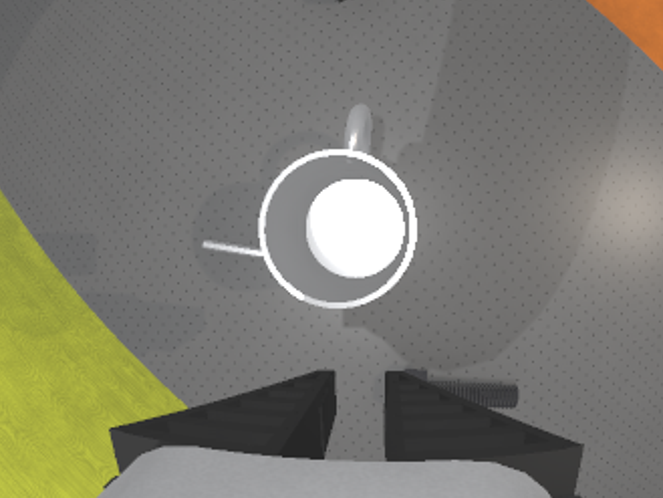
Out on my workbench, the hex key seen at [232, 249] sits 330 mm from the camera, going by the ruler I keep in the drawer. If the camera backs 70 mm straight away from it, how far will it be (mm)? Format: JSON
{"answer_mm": 400}
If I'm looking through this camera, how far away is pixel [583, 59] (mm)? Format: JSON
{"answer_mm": 289}
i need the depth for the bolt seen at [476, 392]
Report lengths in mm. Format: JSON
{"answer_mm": 294}
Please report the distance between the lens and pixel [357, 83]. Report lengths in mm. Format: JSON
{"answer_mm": 317}
